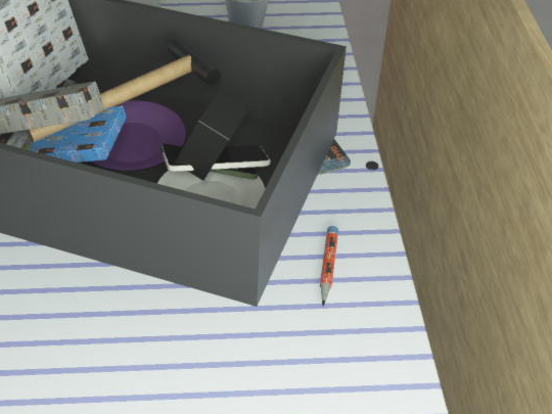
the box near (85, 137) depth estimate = 129.6 cm
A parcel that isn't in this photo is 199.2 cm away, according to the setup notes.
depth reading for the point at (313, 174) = 142.6 cm
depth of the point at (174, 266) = 126.3 cm
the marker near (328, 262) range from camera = 130.6 cm
